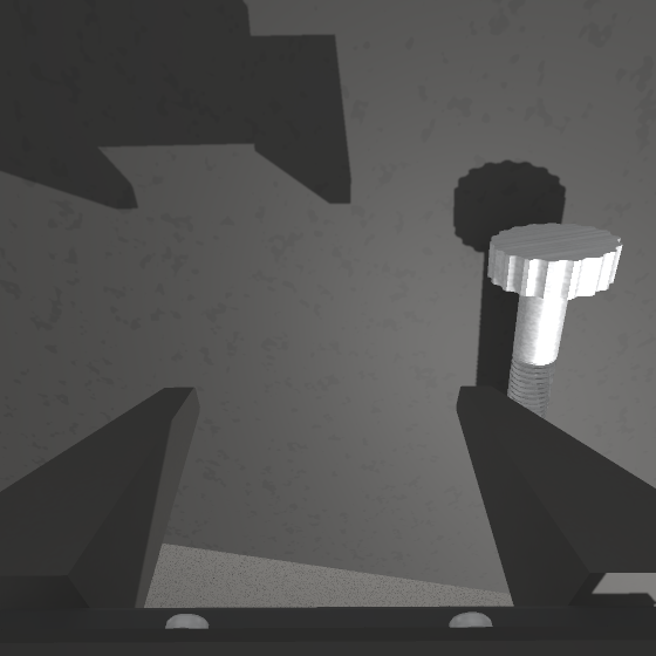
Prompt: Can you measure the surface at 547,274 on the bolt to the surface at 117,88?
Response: About 15 cm.

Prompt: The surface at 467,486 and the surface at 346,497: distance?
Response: About 7 cm.

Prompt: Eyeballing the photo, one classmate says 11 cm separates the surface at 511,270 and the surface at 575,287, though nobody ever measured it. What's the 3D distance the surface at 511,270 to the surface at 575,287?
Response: About 2 cm.

